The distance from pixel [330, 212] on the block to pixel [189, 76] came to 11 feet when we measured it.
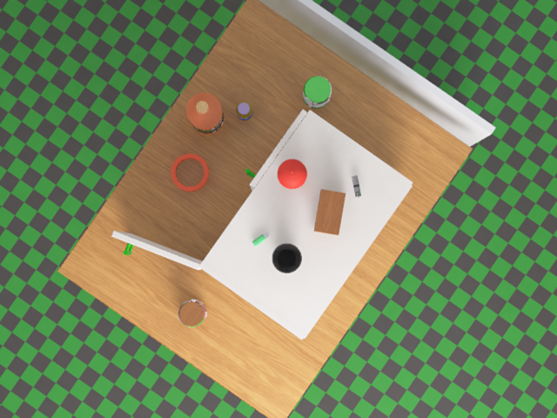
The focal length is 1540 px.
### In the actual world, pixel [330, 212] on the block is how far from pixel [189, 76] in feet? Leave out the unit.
11

